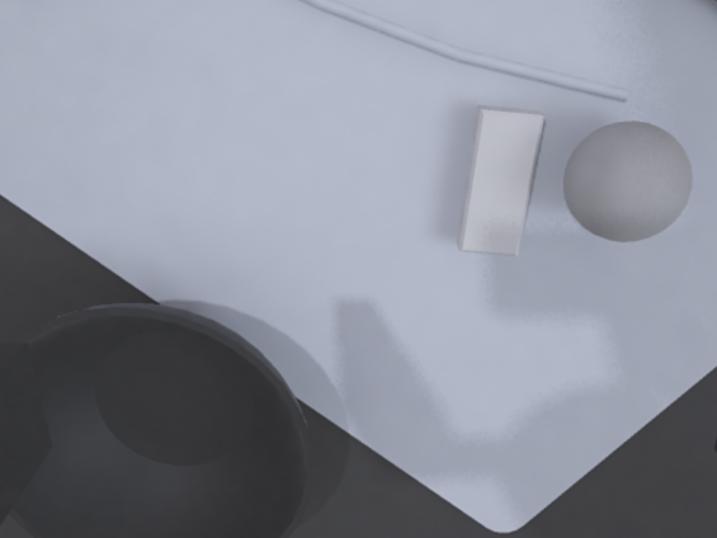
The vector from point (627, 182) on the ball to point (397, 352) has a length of 114 millimeters.
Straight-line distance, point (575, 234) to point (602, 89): 54 millimeters.
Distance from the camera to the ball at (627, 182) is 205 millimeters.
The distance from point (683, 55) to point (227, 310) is 189 millimeters.
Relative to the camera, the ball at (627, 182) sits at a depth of 205 millimeters.
